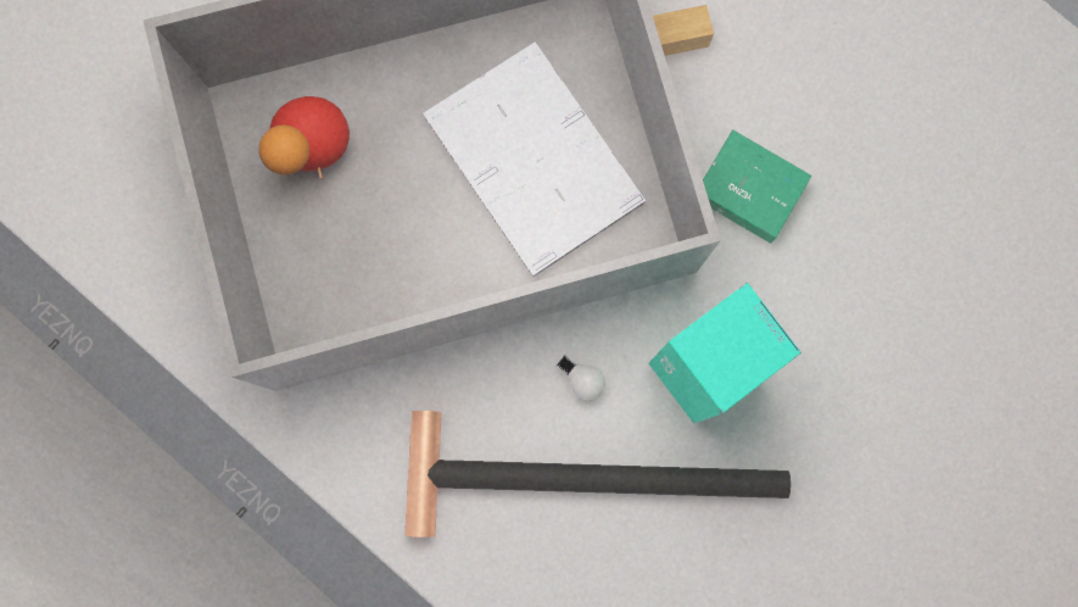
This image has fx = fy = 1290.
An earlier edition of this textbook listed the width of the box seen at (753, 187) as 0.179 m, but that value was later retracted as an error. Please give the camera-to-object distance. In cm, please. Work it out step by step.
Actual size ~ 8.3 cm
Edges: (713, 163), (791, 209)
Apparent size = sqrt((791 - 713)**2 + (209 - 163)**2) = 91 px
Depth = focal length * actual size / apparent size = 1290 * 8.3 / 91 = 117.7 cm
